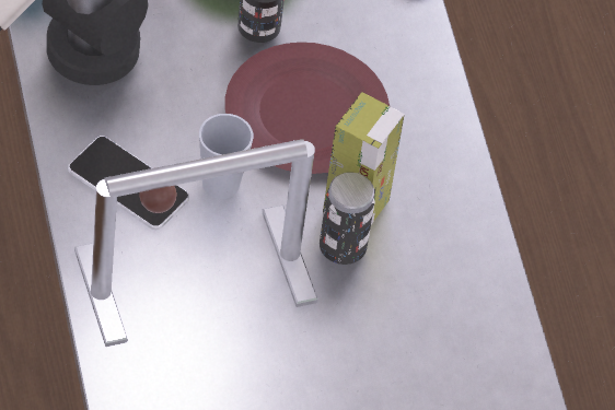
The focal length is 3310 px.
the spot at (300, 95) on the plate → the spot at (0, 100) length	1.2 m
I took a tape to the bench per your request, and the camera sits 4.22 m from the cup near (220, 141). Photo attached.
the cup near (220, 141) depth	4.22 m
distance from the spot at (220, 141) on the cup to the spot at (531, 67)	1.37 m
